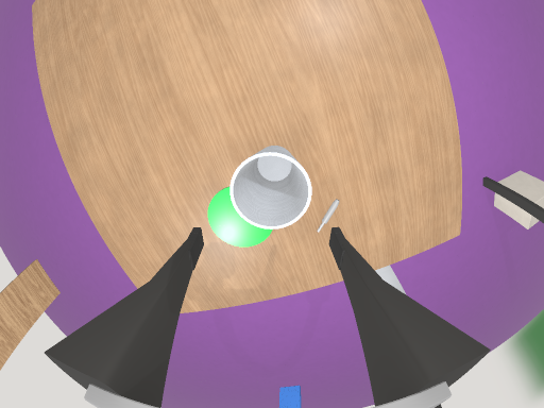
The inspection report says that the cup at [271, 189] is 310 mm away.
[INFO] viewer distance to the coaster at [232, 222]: 367 mm
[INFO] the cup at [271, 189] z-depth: 310 mm
